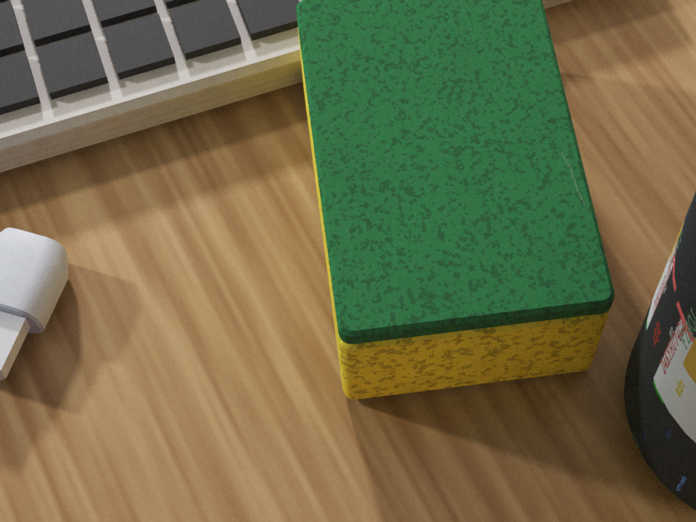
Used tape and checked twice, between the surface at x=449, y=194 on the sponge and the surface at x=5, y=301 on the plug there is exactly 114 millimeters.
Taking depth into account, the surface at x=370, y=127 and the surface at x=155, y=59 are 74 millimeters apart.
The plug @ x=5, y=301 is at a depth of 324 millimeters.
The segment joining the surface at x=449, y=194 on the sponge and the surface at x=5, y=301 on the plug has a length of 114 millimeters.
